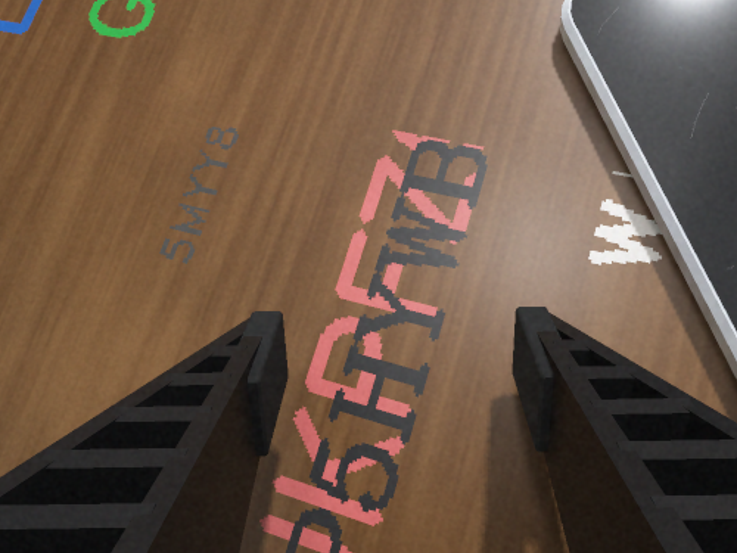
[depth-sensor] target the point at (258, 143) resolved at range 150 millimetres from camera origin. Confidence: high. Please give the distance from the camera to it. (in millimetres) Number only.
150
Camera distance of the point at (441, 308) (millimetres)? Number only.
130
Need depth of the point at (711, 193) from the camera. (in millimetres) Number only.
118
